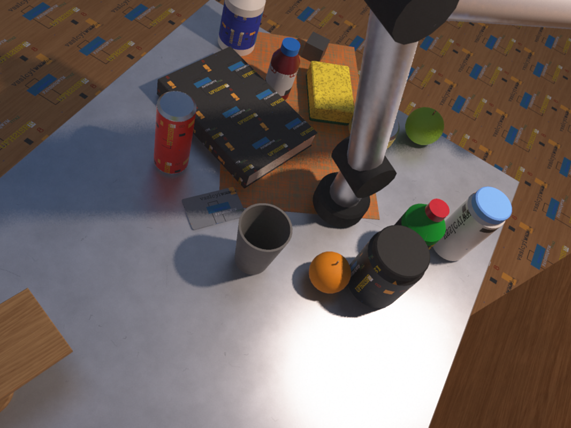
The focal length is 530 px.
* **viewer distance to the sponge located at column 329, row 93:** 929 millimeters
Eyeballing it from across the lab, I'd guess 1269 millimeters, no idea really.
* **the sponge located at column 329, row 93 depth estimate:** 929 millimeters
